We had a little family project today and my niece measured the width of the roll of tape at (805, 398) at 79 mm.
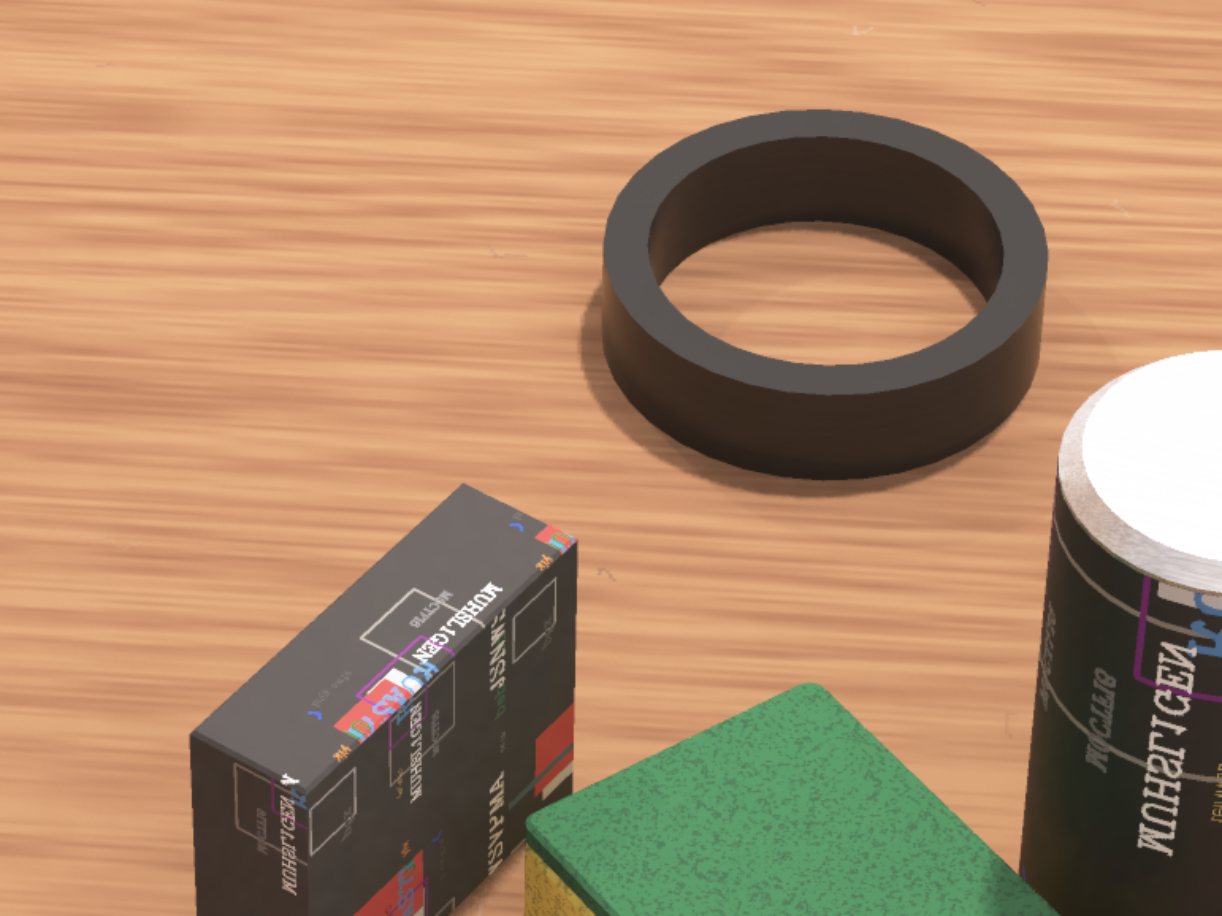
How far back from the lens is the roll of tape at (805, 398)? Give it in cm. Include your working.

Real size = 7.9 cm (your figure)
Edge pixels: (602, 276), (1041, 313)
Size in the image = √((1041 − 602)² + (313 − 276)²) = 441 px
Focal length ≈ 6070 px
Depth = focal length × real size / size in the image = 6070 × 7.9 / 441 = 108.7 cm
